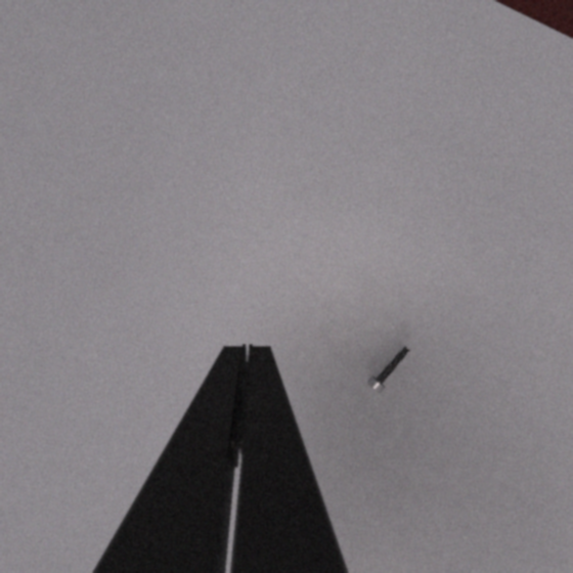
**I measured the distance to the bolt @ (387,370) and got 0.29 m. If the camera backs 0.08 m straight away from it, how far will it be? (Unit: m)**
0.37 m.

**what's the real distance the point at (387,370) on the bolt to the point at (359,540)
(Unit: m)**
0.147 m.

